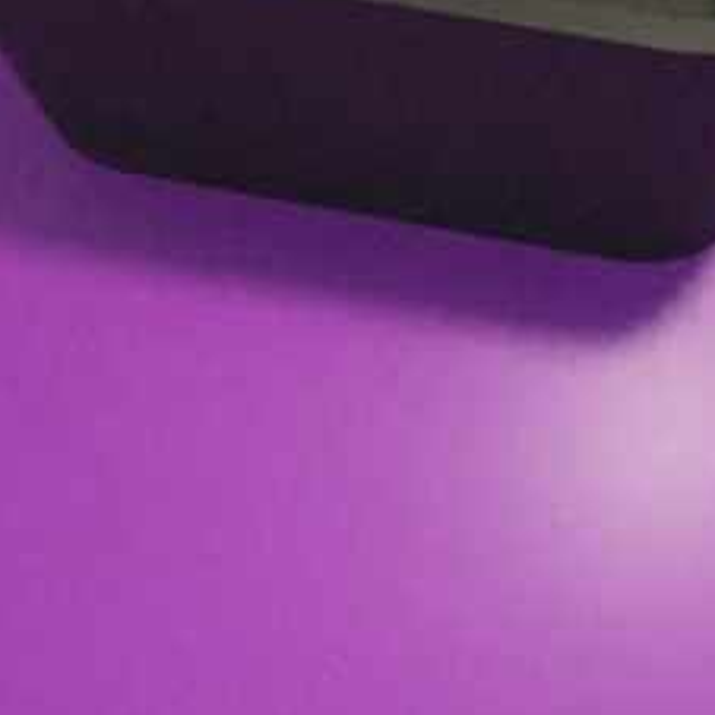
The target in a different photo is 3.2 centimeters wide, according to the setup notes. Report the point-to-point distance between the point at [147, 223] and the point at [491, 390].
The segment joining the point at [147, 223] and the point at [491, 390] has a length of 9.4 centimeters.
